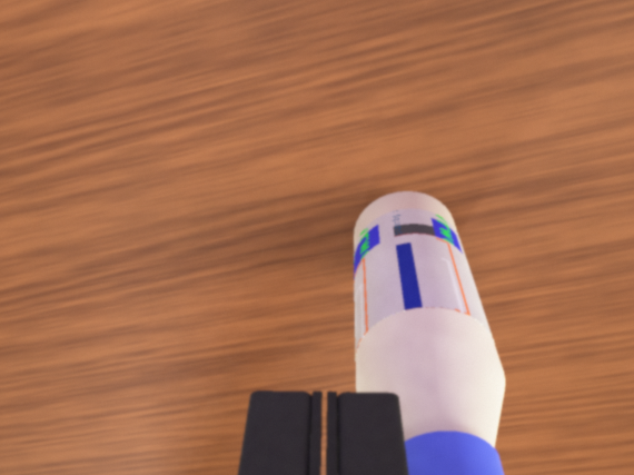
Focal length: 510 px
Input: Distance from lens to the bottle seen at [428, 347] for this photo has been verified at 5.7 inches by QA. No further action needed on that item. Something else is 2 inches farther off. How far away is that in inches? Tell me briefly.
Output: That comes to 7.7 inches.
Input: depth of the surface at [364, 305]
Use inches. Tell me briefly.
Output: 6.9 inches from the camera.
